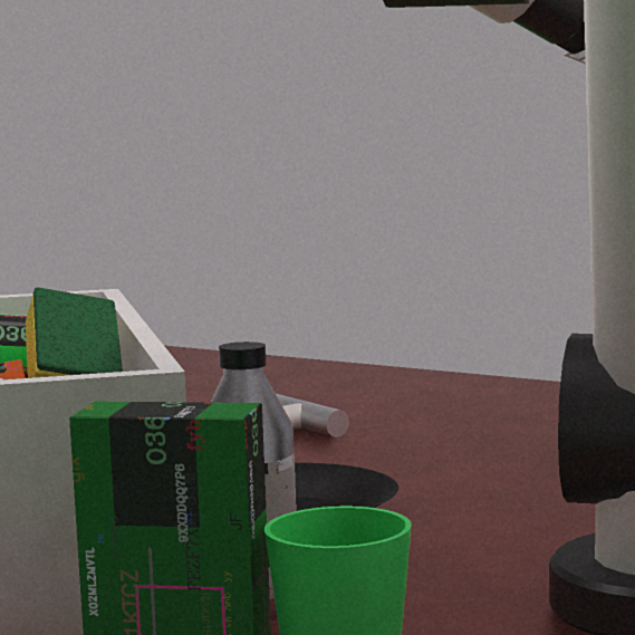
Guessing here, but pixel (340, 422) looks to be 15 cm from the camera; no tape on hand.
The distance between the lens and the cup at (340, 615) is 83.4 cm.
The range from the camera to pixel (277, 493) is 103.8 cm.
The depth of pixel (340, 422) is 156.2 cm.
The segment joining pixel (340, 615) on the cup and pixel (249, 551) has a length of 5.9 cm.
